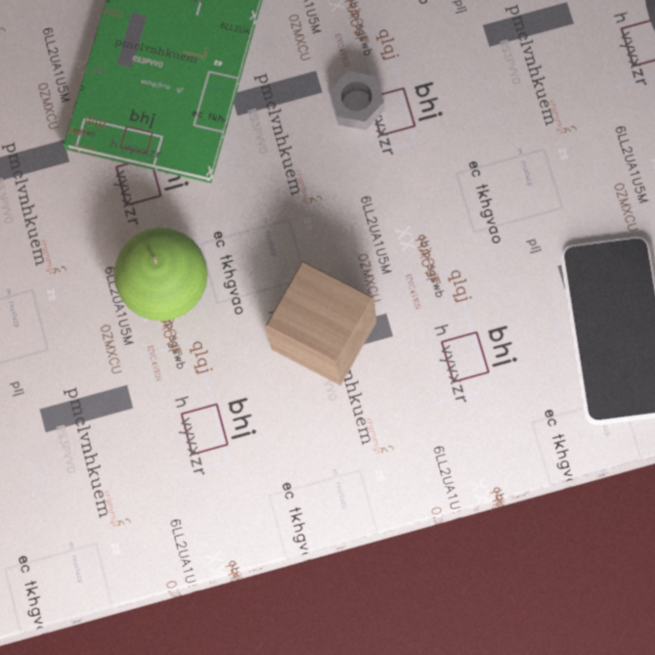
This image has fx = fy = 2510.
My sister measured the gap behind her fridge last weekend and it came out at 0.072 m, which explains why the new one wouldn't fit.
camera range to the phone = 1.9 m.
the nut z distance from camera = 2 m.
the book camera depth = 2 m.
